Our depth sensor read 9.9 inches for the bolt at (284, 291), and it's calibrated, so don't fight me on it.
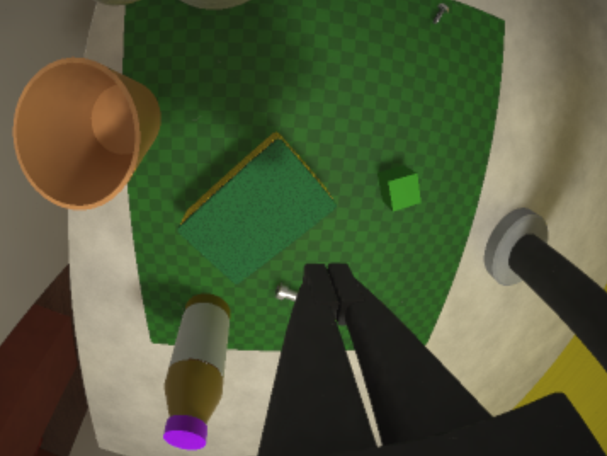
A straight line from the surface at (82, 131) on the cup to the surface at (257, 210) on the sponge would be 5.2 inches long.
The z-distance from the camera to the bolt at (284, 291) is 9.9 inches.
